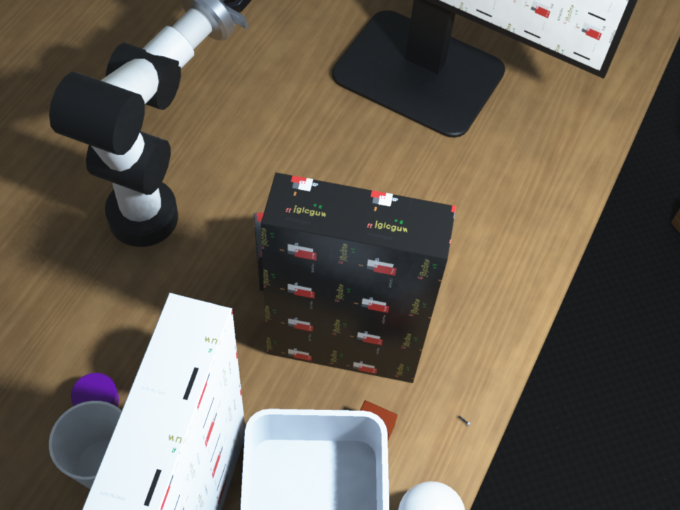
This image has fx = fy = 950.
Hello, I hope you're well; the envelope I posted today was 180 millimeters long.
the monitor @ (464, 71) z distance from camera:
1402 millimeters.
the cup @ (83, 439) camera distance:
1075 millimeters.
